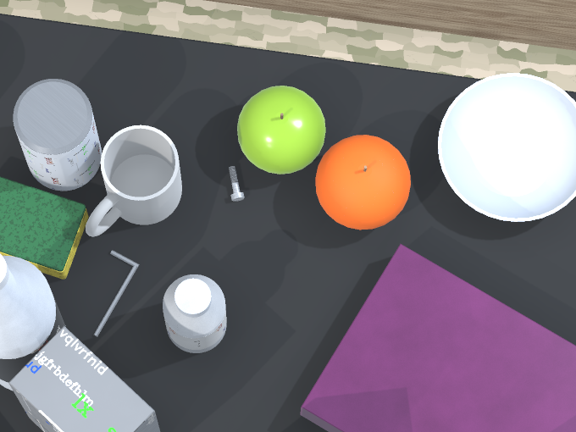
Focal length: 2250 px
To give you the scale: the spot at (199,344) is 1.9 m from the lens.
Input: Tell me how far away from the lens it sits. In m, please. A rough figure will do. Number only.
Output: 1.9
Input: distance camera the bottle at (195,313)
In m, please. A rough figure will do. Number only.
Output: 1.8
